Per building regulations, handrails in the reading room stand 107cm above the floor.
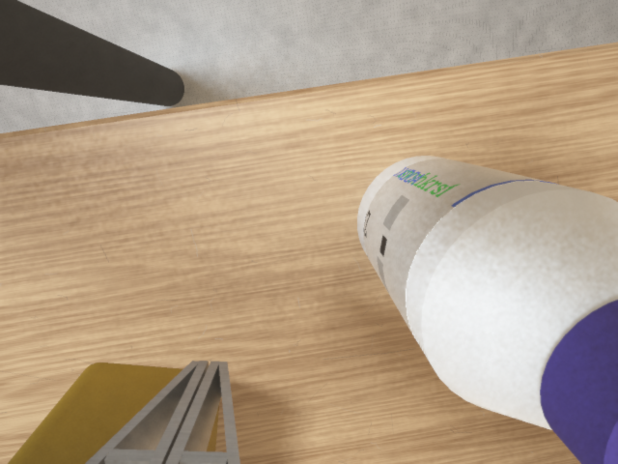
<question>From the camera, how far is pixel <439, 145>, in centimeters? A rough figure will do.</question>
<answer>15cm.</answer>
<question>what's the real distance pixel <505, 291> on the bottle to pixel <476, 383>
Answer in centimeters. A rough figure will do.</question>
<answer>2cm.</answer>
